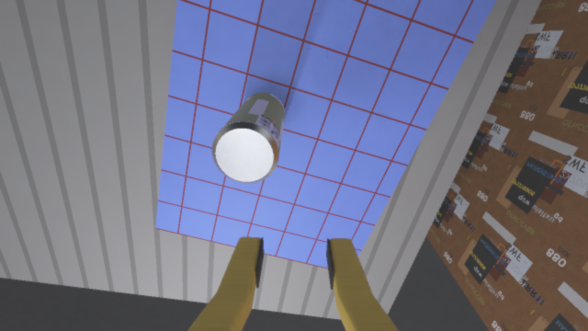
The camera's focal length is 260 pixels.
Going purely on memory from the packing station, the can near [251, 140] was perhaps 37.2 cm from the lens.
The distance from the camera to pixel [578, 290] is 40.3 cm.
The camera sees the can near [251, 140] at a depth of 20 cm.
